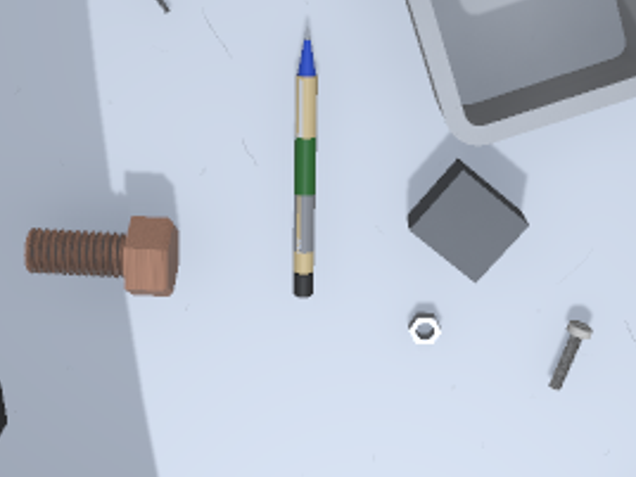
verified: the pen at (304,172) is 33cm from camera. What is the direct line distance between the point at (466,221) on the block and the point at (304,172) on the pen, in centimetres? about 5.8 centimeters
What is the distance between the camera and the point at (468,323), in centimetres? about 35.4 centimeters
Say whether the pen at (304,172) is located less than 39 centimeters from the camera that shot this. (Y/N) Y
